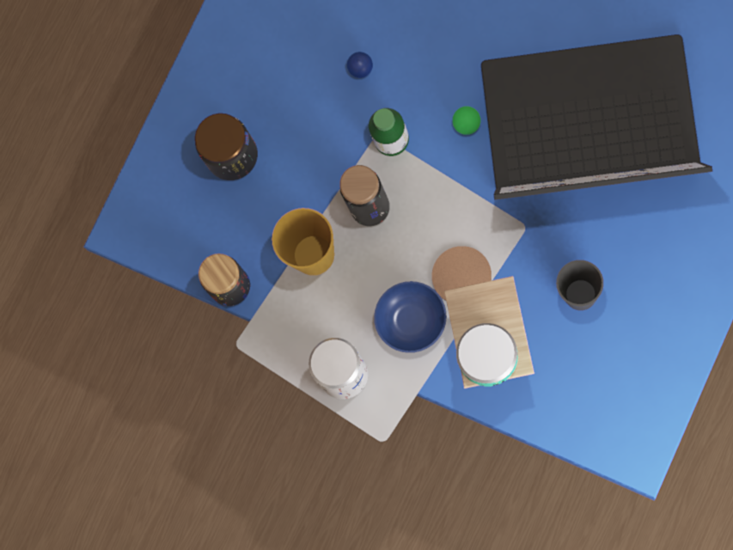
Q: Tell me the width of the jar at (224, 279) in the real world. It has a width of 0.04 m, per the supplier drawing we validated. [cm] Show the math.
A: Real size ≈ 4.0 cm (given)
There's nothing to calculate: the width is 4.0 cm.
